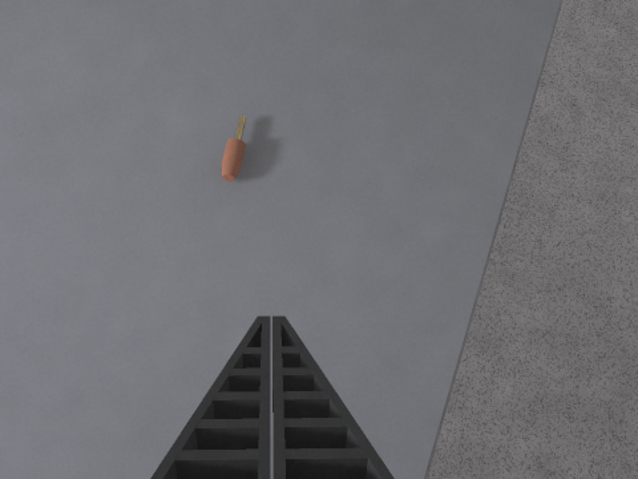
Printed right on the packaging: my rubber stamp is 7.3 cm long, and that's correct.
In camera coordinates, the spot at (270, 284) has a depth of 25.2 cm.
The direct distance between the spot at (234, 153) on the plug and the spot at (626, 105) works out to 128.9 cm.
